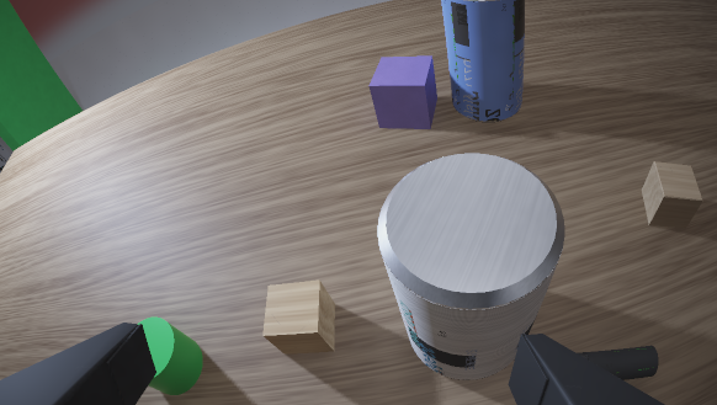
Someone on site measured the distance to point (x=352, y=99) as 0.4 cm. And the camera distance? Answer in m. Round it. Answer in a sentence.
About 0.4 meters, going by the photo. Is 0.4 cm a typo?
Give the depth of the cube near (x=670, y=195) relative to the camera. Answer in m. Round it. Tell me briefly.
Looks like 0.21 meters.
